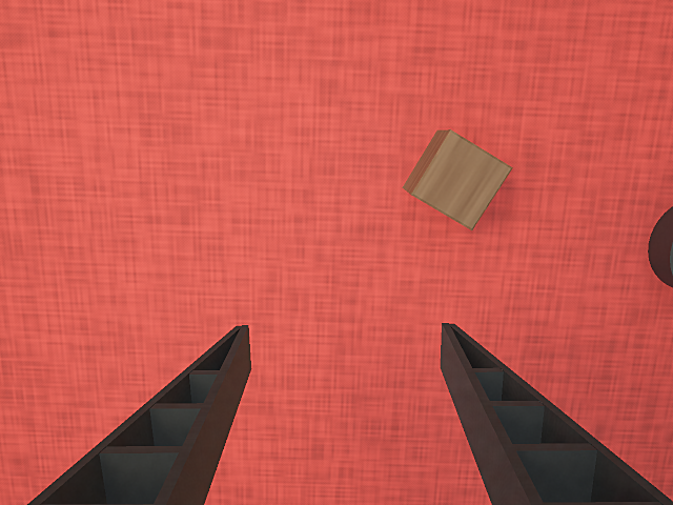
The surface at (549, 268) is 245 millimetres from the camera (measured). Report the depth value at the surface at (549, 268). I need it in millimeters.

245 millimetres

